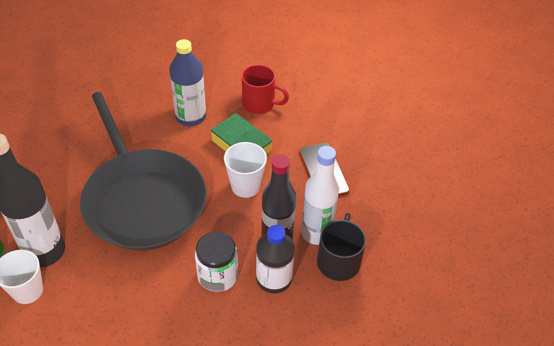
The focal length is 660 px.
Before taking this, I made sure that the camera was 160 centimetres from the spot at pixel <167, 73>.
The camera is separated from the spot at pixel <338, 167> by 141 centimetres.
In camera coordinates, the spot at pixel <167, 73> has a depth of 160 centimetres.
